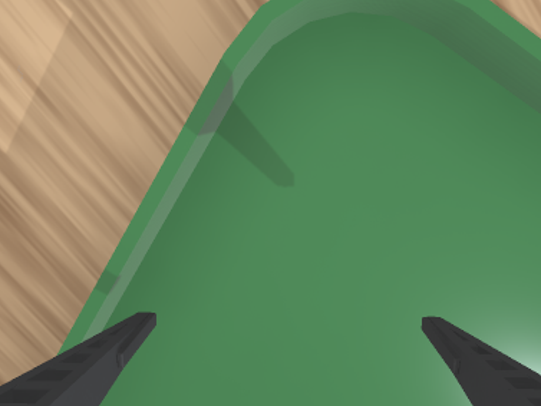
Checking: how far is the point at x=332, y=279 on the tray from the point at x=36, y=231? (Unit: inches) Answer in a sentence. The point at x=332, y=279 on the tray and the point at x=36, y=231 are 5.2 inches apart.
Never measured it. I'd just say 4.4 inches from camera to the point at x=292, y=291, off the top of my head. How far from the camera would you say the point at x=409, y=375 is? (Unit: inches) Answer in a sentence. Relative to the camera, the point at x=409, y=375 sits at a depth of 7.4 inches.
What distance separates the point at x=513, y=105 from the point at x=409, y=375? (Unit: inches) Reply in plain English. Straight-line distance, the point at x=513, y=105 to the point at x=409, y=375: 5.1 inches.
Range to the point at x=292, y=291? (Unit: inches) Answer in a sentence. Measured from the camera, the point at x=292, y=291 is 7.2 inches away.
